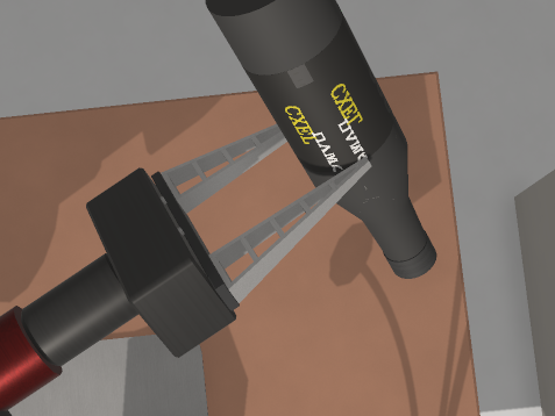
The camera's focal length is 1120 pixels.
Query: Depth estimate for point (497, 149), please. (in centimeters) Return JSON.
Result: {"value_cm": 161.7}
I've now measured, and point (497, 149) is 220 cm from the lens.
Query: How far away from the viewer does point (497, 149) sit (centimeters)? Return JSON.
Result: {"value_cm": 220}
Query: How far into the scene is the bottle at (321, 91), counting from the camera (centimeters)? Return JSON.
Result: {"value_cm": 80}
